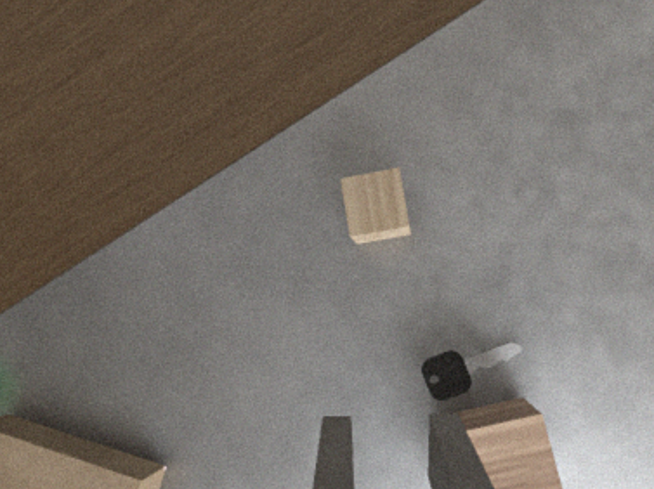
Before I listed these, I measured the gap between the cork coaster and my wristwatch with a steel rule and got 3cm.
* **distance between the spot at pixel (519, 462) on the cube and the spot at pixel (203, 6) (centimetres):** 117.9
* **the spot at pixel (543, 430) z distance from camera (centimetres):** 18.7
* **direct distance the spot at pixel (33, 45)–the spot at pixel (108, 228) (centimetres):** 43.1
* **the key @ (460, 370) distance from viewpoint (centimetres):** 22.8
